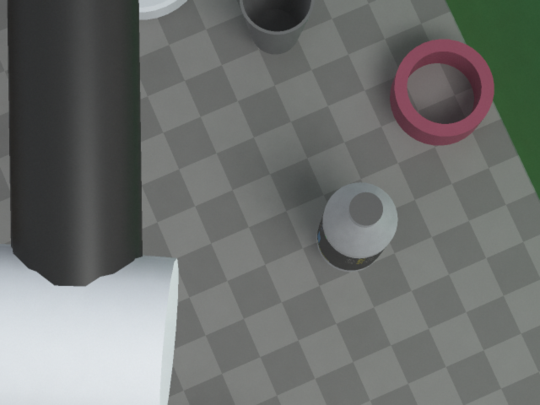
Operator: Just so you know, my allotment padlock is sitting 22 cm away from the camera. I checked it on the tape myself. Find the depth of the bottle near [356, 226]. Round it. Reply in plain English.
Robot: Along the camera's viewing axis, the bottle near [356, 226] is 121 cm out.
